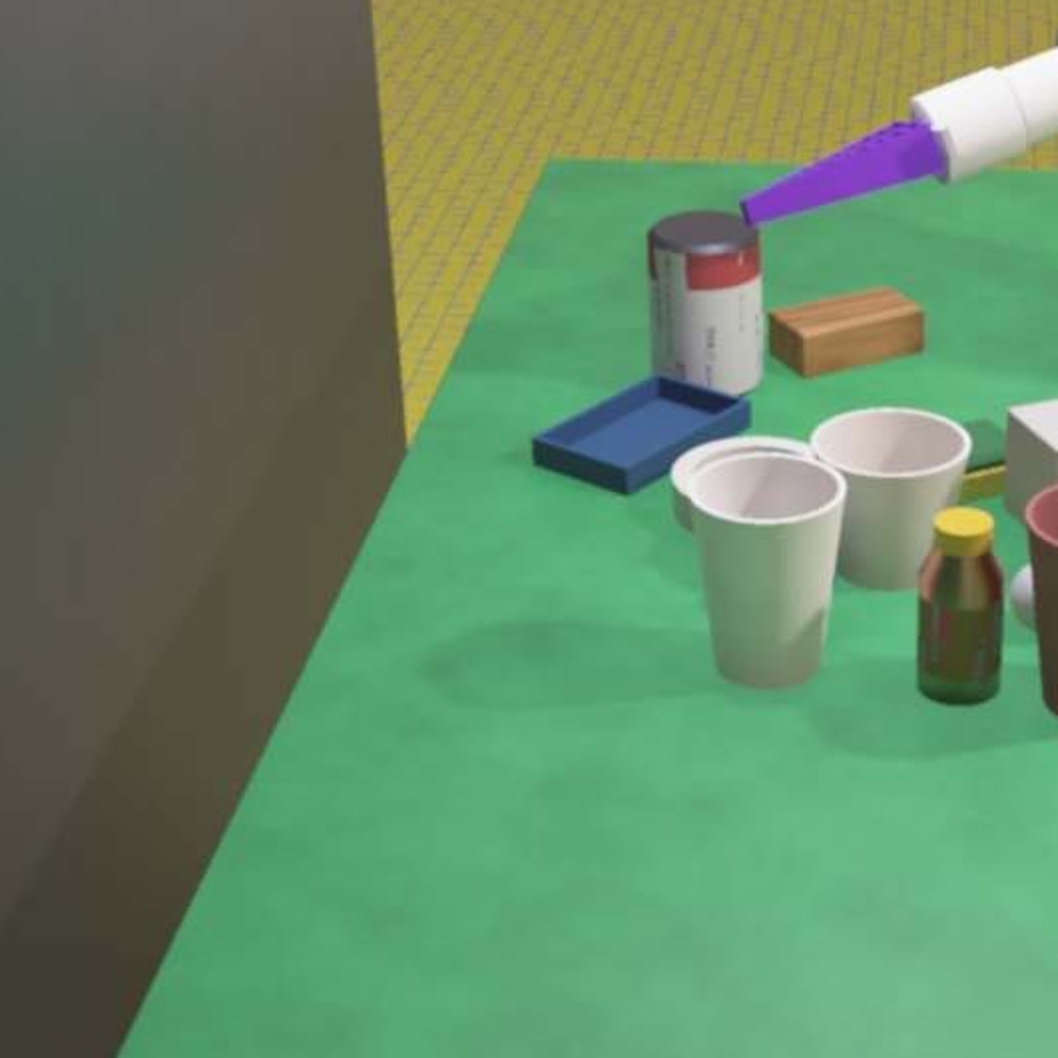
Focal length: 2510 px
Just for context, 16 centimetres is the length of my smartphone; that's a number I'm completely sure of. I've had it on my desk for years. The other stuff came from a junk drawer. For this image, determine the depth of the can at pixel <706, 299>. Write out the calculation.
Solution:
Physical size ≈ 11.3 cm
Opposite edges: (703, 211), (706, 385)
Size in the image = √((706 - 703)² + (385 - 211)²) = 174 px
Depth = focal length × physical size / size in the image = 2510 × 11.3 / 174 = 163.0 cm
